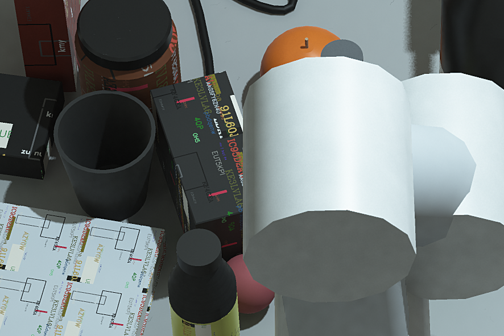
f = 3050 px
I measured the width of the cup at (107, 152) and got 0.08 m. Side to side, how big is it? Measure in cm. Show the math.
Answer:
Real size ≈ 8.0 cm (from the question)
There's nothing to calculate: the width is 8.0 cm.
